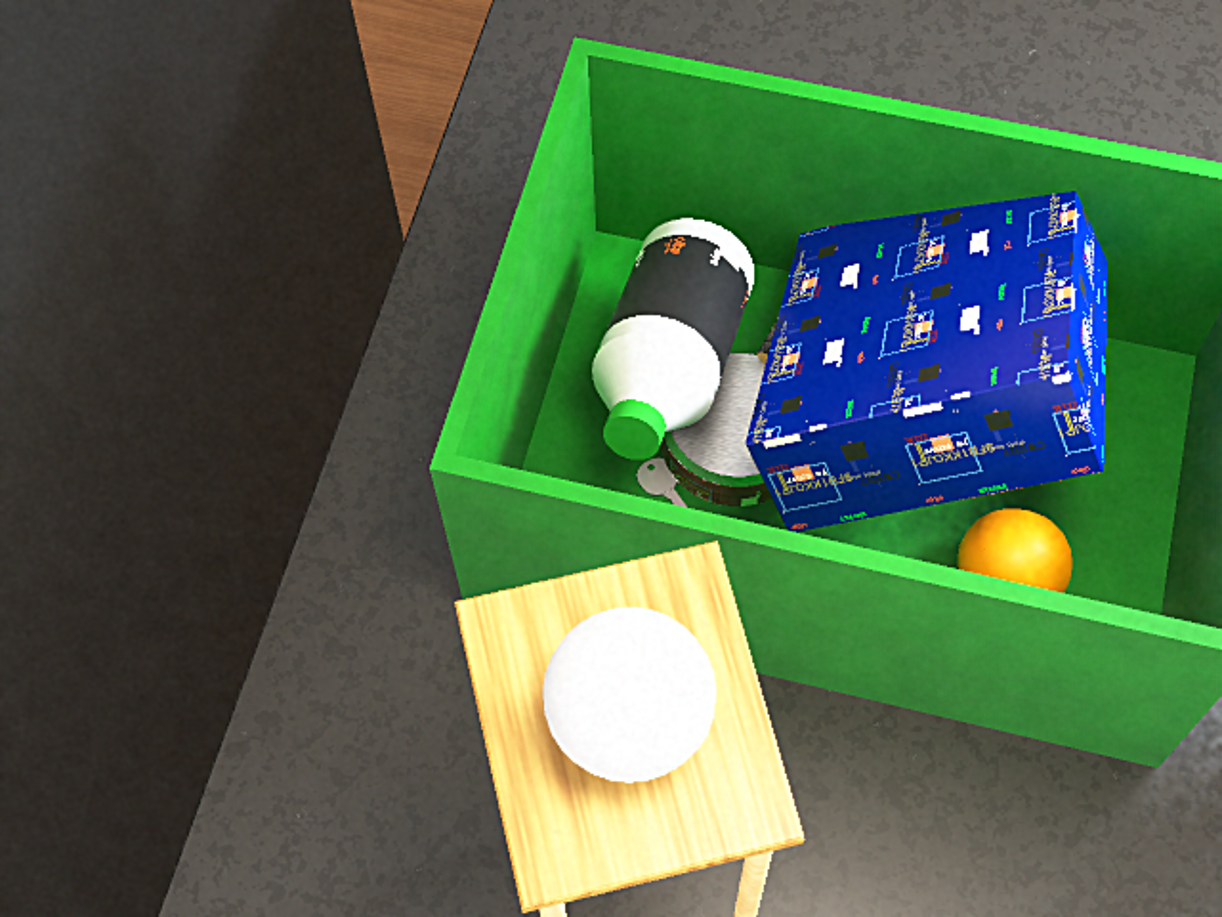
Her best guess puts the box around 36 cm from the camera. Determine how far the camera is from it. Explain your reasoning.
Real size ≈ 17.4 cm
Endpoints: (760, 386), (1104, 337)
Size in pixels = √((1104 - 760)² + (386 - 337)²) = 347 px
Focal length ≈ 1800 px
Depth = focal length · real size / size in pixels = 1800 · 17.4 / 347 = 90.3 cm
